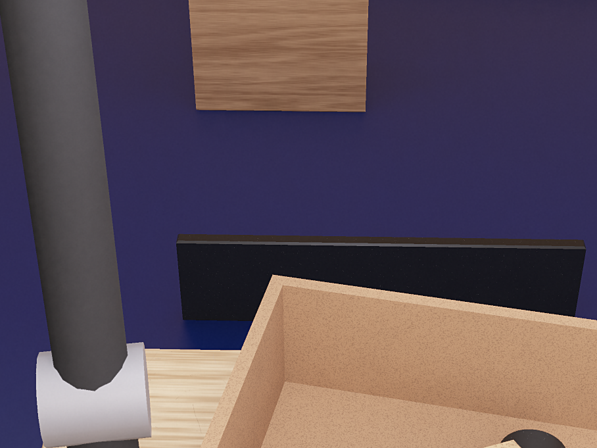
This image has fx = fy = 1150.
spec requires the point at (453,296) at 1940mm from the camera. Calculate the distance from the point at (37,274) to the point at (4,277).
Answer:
70mm
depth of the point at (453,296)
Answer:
2379mm
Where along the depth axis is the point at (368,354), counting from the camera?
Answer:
1056mm
